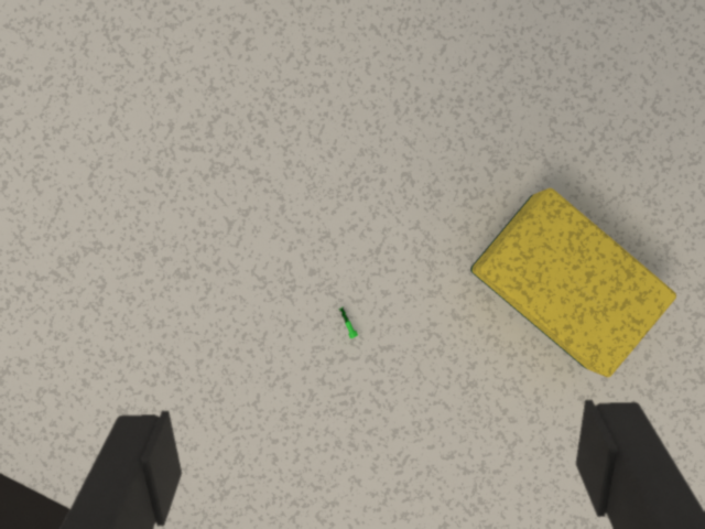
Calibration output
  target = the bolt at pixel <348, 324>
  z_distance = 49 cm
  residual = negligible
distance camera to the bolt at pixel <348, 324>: 49 cm
